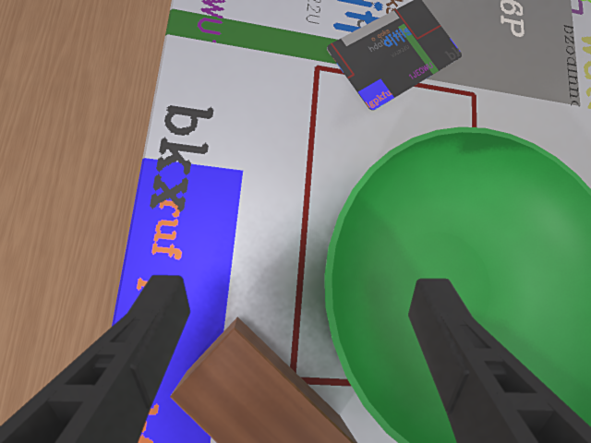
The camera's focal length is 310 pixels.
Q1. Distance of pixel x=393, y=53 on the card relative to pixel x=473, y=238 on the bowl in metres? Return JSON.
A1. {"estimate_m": 0.136}

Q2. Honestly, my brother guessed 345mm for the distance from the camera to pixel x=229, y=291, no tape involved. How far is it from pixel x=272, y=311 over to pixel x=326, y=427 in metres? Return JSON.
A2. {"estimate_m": 0.062}

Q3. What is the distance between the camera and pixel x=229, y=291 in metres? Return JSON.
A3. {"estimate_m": 0.174}

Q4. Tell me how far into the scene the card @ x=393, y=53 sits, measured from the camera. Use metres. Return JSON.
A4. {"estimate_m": 0.215}

